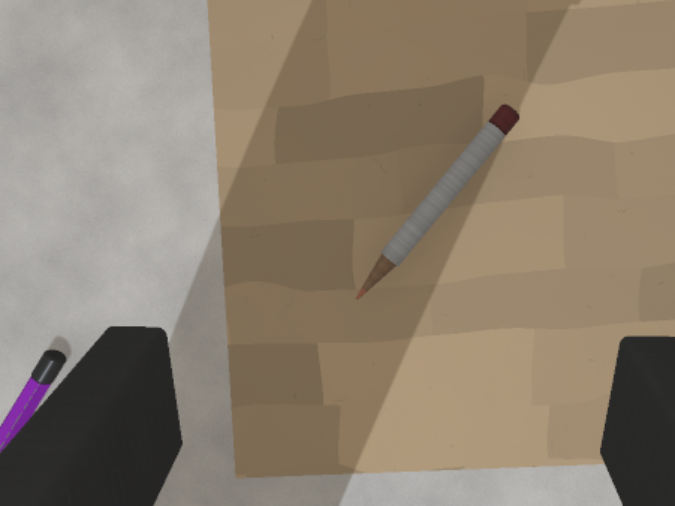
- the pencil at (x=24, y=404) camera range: 31 centimeters
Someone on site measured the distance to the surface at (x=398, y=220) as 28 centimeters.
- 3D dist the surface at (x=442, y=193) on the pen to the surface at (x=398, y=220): 3 centimeters
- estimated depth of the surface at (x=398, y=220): 28 centimeters
